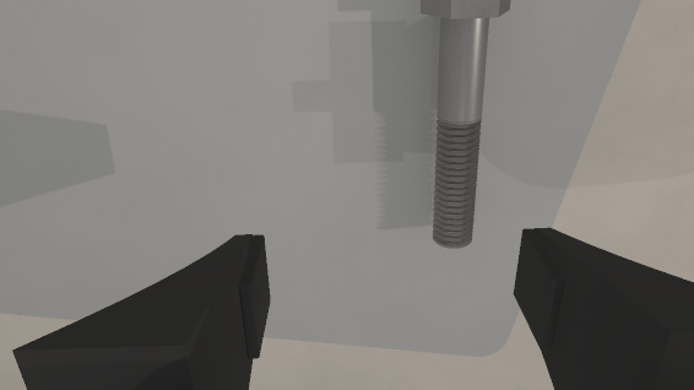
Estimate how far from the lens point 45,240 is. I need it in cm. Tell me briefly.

Maybe 21.6 cm.

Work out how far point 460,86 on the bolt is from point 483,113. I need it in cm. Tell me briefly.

The distance is about 3 cm.

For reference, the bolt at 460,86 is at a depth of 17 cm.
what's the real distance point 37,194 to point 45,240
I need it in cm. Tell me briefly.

It comes to 2.2 cm.

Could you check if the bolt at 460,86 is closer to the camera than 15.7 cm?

No

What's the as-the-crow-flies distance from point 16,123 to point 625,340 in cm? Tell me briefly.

20.5 cm

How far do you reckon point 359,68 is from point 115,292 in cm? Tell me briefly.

I get 14.4 cm.

